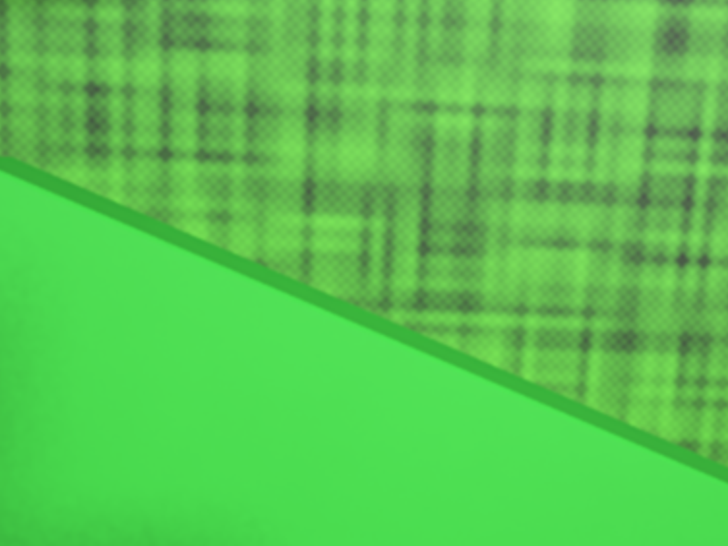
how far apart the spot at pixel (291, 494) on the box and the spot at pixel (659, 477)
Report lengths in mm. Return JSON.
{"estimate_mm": 77}

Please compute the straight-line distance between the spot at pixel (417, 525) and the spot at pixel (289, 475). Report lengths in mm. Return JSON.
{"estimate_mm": 29}

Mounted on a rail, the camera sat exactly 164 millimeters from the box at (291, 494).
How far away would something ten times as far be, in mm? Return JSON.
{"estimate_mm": 1640}

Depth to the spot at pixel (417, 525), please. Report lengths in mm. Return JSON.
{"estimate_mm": 165}

